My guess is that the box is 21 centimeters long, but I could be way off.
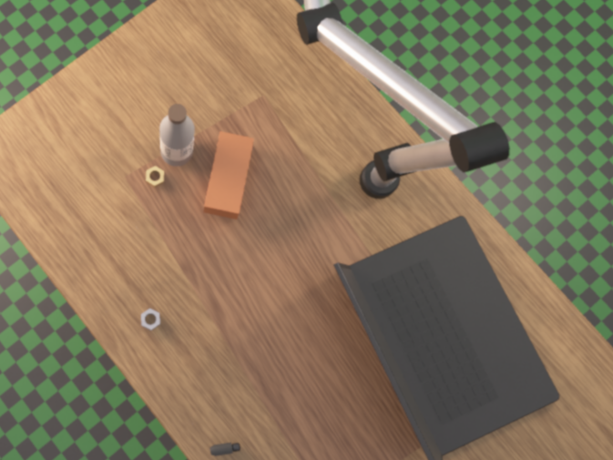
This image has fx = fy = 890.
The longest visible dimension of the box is 15 centimeters.
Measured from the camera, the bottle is 149 centimeters away.
